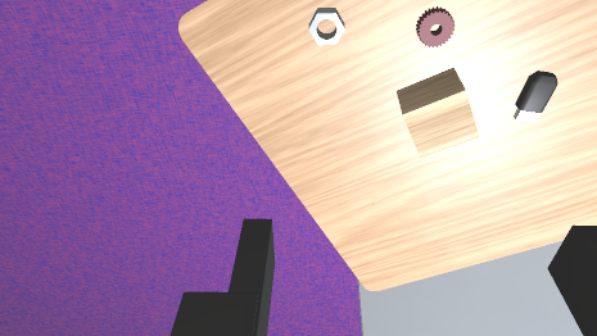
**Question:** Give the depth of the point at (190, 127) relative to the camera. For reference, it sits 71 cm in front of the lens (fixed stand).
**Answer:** 71 cm.

